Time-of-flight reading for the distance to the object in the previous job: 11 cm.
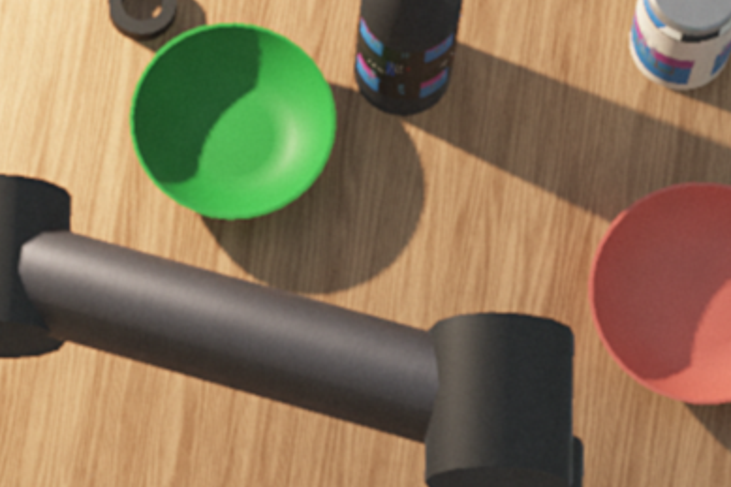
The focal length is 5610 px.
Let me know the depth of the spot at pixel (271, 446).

about 424 cm

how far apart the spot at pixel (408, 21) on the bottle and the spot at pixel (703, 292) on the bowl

about 34 cm

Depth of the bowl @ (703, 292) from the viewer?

about 428 cm

